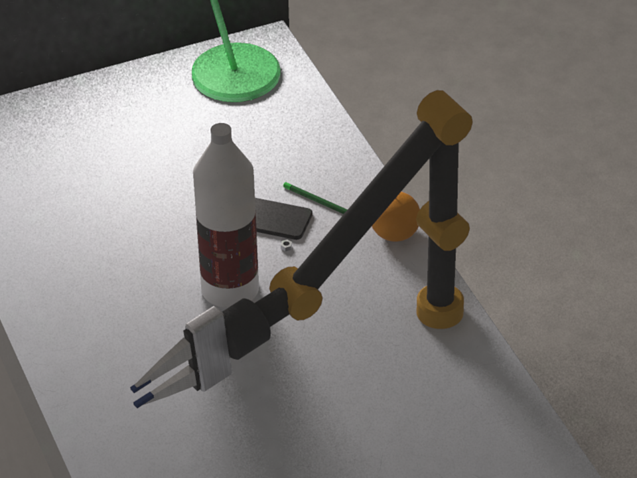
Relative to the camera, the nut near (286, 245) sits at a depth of 10.8 ft.
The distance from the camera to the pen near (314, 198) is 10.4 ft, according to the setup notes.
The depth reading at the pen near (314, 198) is 10.4 ft.
